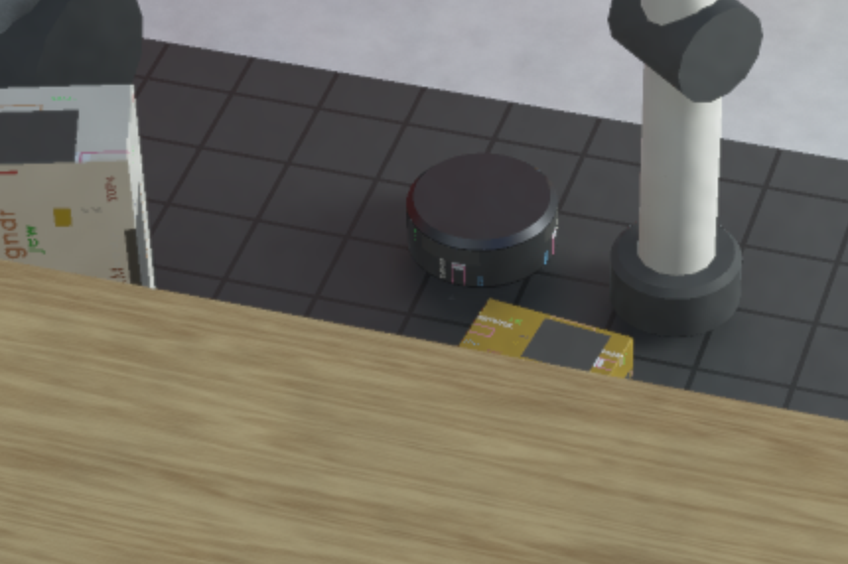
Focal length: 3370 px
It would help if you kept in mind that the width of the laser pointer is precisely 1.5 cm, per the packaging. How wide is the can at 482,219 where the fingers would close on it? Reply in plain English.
The can at 482,219: about 8 cm.
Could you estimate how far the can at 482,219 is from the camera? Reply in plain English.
The can at 482,219 sits about 187 cm away.
